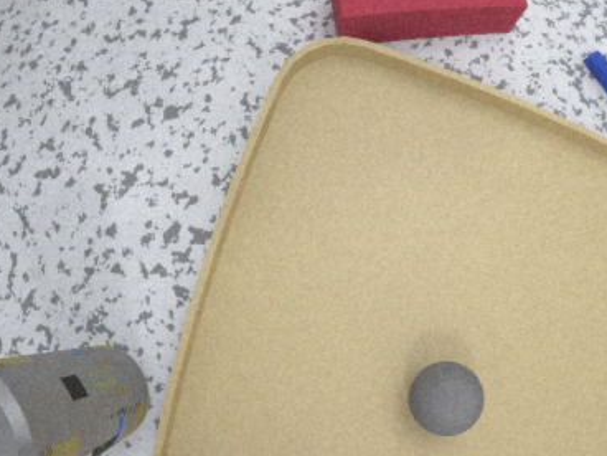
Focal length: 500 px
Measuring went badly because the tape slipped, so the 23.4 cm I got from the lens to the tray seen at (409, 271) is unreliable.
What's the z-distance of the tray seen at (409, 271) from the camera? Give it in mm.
roughly 273 mm

